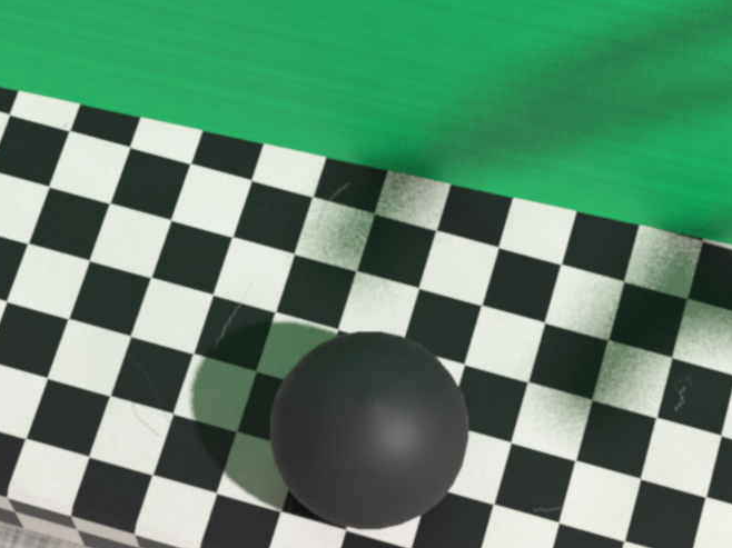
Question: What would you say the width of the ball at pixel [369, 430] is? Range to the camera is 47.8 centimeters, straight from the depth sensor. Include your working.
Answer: Depth = 47.8 cm (given)
Opposite edges: (270, 430), (467, 430)
Apparent span = 467 − 270 = 197 px
Focal length ≈ 2110 px
Physical span = depth × apparent span / focal length = 47.8 × 197 / 2110 = 4.5 cm
